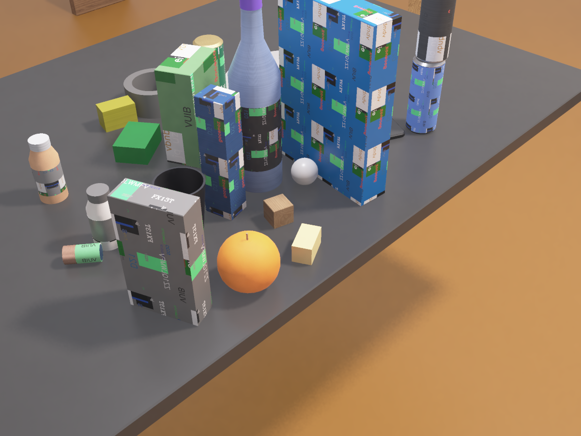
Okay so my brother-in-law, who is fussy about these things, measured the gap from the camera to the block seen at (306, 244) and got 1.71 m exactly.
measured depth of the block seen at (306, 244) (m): 1.71
